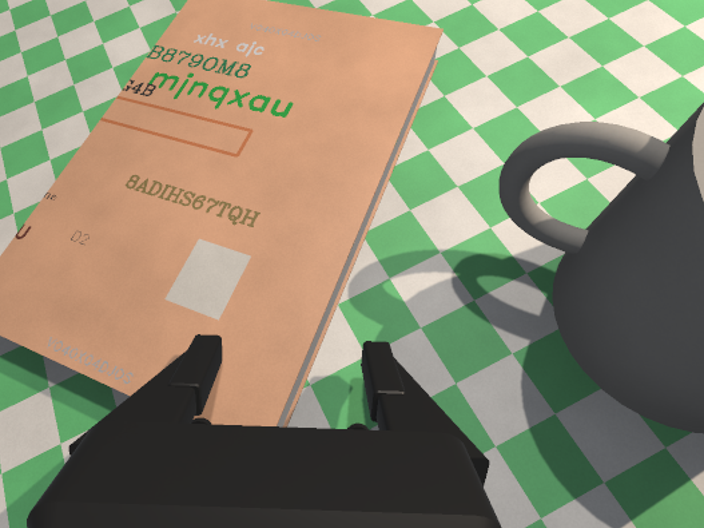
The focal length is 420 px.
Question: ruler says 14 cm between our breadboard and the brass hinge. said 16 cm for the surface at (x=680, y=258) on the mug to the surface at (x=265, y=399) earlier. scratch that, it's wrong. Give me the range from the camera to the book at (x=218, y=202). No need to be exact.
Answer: Somewhere near 18 cm.

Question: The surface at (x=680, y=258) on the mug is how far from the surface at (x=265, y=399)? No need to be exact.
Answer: The distance is about 13 cm.

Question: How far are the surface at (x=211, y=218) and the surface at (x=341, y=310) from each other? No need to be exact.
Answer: ~7 cm

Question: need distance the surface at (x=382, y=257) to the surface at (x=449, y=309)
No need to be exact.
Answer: That's roughly 4 cm.

